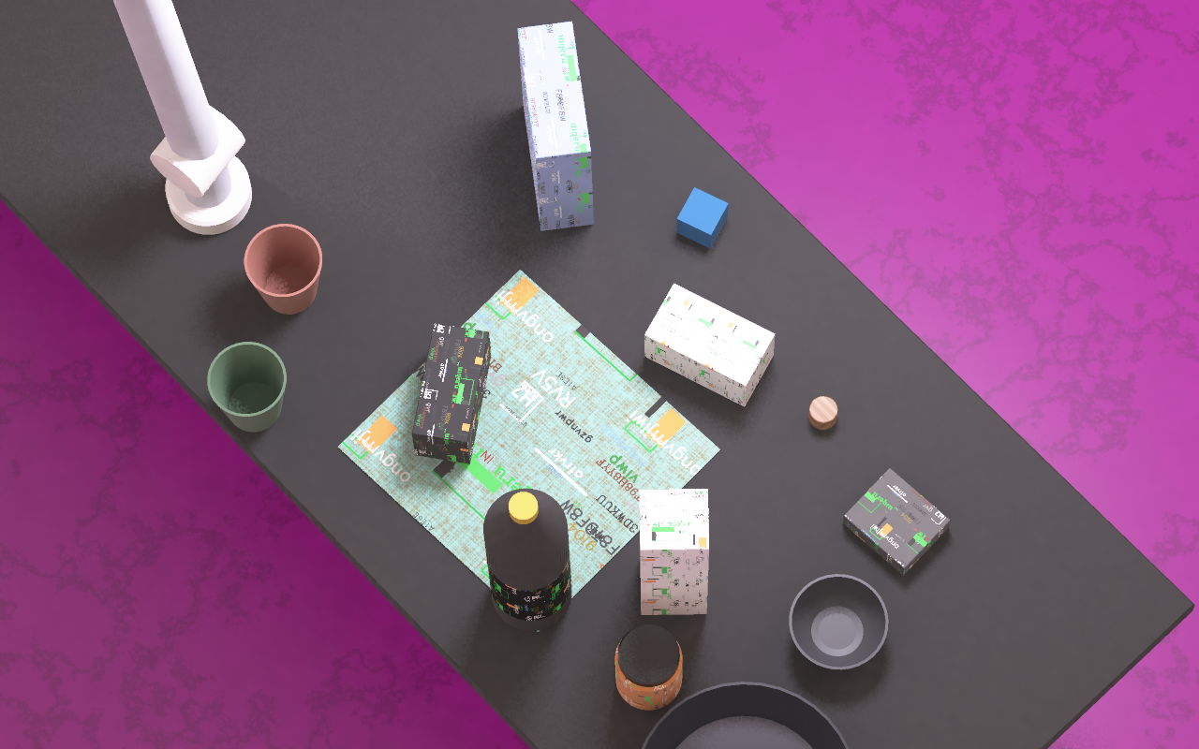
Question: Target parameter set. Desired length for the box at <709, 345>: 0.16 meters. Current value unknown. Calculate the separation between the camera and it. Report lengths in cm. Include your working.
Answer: True span ≈ 13.3 cm
Endpoints: (654, 317), (763, 372)
Apparent span = √((763 − 654)² + (372 − 317)²) = 122 px
Focal length ≈ 4320 px
Distance from the camera = focal length × true span ÷ apparent span = 4320 × 13.3 ÷ 122 = 471.0 cm
